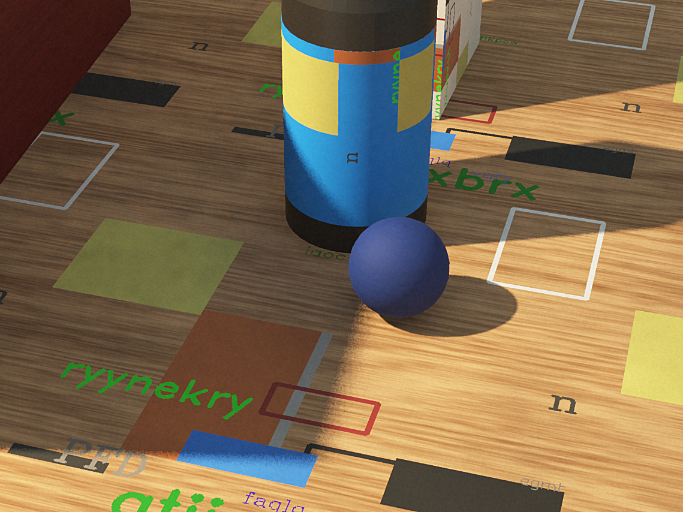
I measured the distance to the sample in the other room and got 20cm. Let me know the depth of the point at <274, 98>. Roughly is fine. 73cm.
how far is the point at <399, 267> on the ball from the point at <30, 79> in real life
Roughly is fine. 24cm.
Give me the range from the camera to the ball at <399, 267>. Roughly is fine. 55cm.
